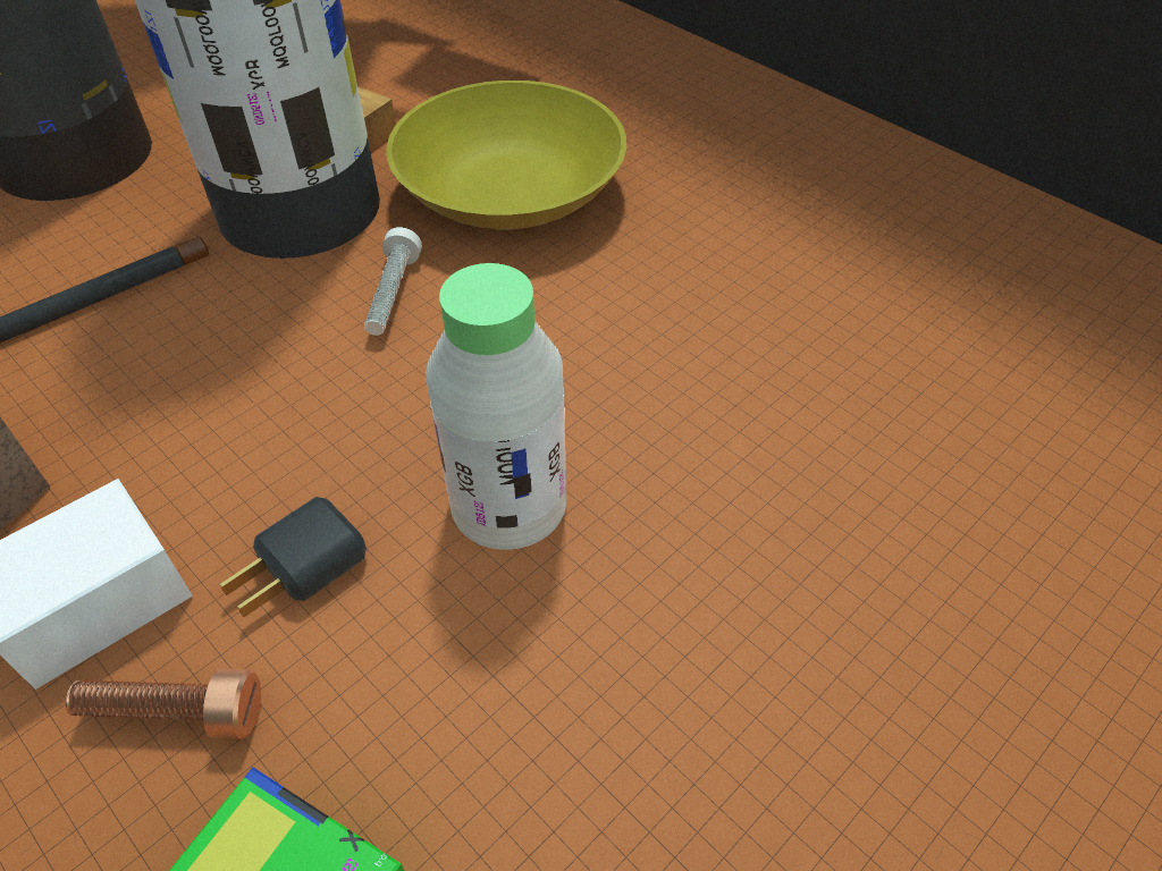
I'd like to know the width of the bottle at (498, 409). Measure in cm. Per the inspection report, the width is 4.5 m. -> 4.5 m can't be right. It looks like about 4.5 cm.
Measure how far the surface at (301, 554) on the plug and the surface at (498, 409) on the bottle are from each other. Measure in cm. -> Roughly 10.1 cm.
